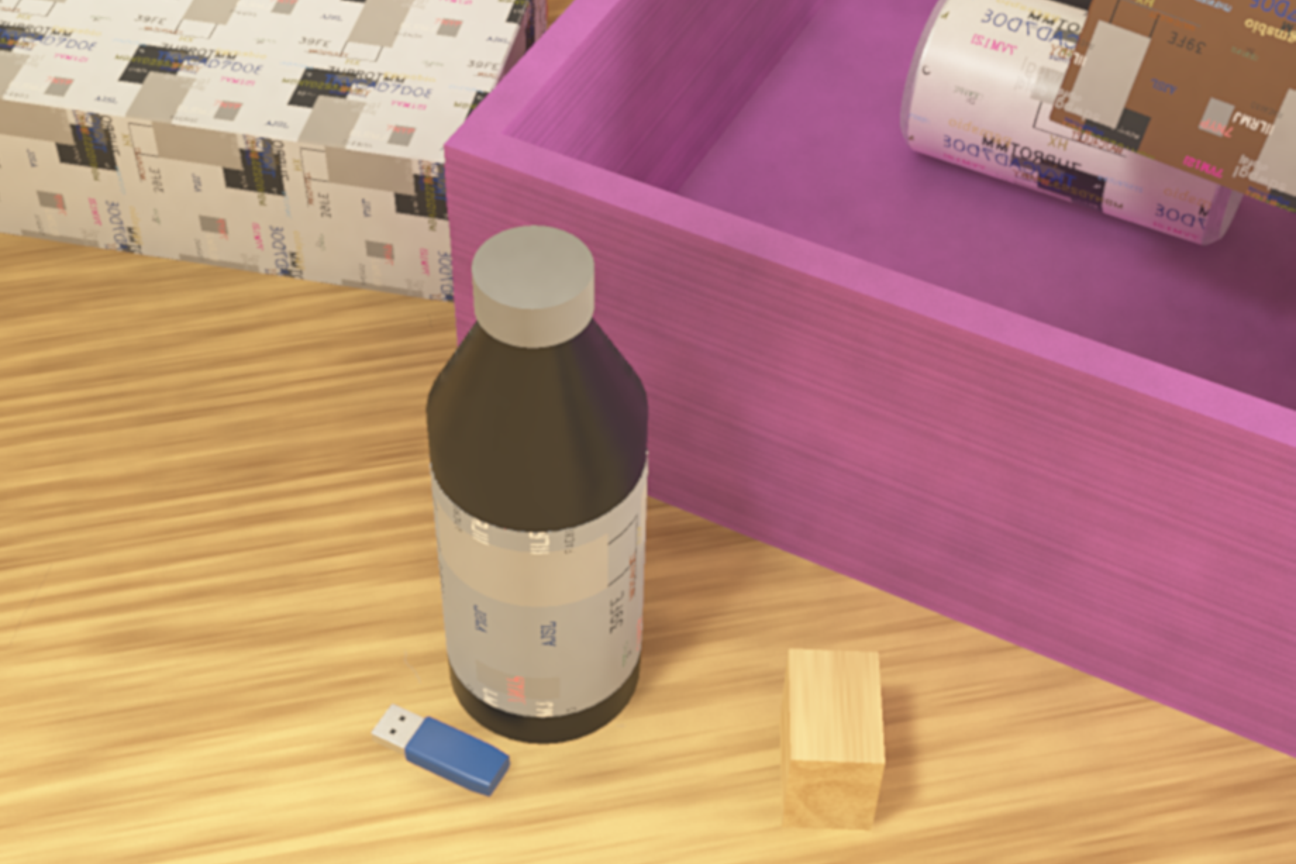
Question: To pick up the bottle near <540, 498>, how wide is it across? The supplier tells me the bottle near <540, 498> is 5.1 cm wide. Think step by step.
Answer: True size ≈ 5.1 cm (as stated)
There's nothing to calculate: the width is 5.1 cm.
